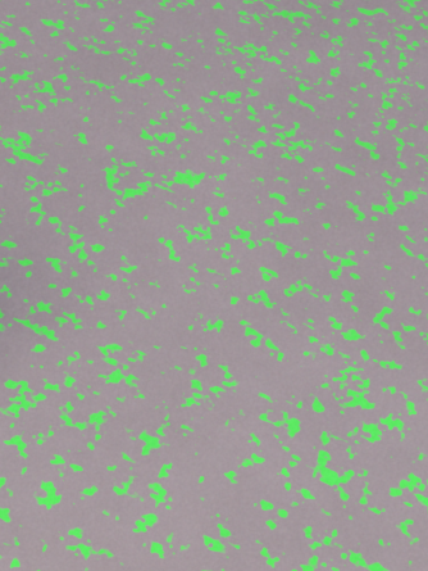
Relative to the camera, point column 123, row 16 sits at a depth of 72.6 cm.
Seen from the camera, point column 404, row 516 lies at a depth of 52.7 cm.
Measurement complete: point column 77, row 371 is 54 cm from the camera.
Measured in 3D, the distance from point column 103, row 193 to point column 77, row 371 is 11.4 cm.
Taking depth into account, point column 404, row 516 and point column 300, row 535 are 4.7 cm apart.
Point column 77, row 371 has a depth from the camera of 54 cm.
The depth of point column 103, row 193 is 62 cm.
